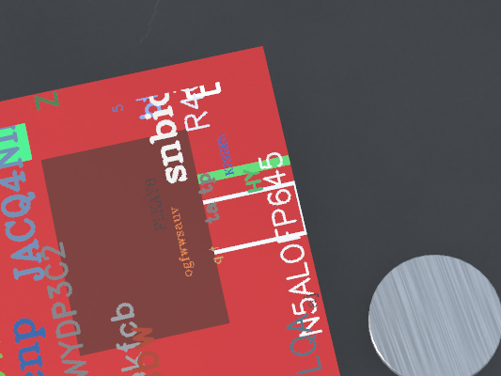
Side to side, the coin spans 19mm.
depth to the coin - 235mm
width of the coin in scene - 19mm
